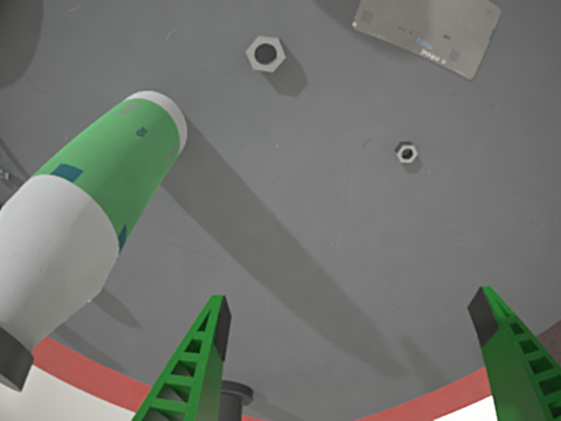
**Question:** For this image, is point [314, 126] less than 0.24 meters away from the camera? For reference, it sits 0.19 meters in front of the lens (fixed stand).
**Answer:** yes

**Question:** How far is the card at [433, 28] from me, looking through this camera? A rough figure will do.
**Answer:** It's 0.14 meters away.

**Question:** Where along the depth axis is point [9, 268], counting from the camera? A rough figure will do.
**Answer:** It's 0.07 meters away.

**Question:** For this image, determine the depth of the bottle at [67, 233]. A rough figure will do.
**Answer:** It's 0.09 meters away.

